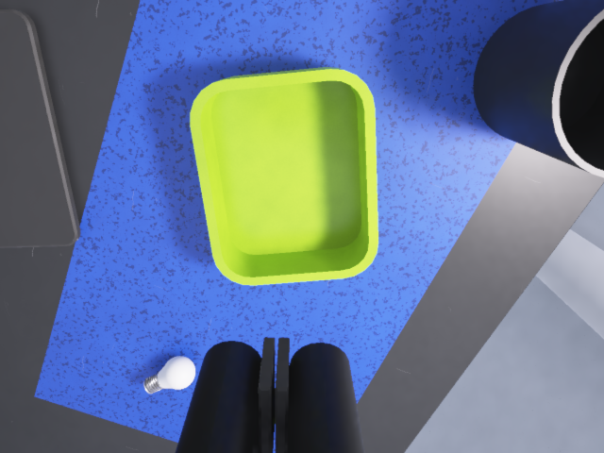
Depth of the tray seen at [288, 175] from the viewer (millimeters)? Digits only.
313

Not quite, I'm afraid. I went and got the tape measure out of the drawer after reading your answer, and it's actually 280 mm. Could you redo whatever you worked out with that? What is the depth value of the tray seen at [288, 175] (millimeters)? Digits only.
280

